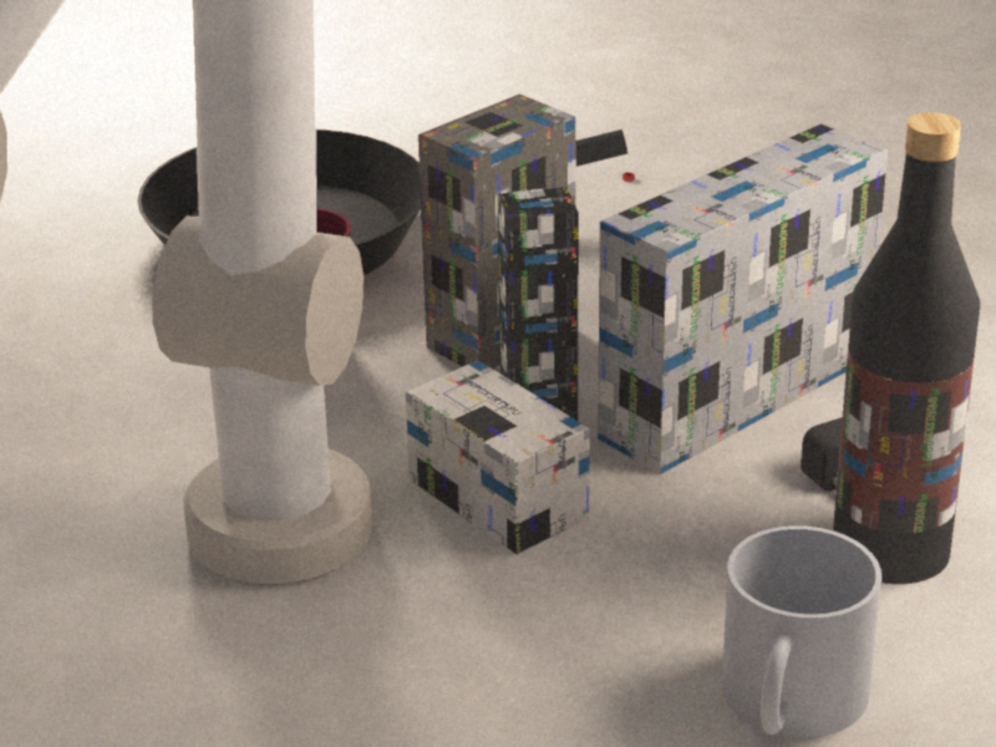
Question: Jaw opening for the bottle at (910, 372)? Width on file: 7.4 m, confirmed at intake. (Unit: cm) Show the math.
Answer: 7.4 m can't be right, so I'll go by the picture.
Depth ≈ 124.1 cm
Edges: (849, 341), (974, 355)
Span in pixels = sqrt((974 - 849)^2 + (355 - 341)^2) = 126 px
Focal length ≈ 2070 px
Physical span = depth * span in pixels / focal length = 124.1 * 126 / 2070 = 7.6 cm
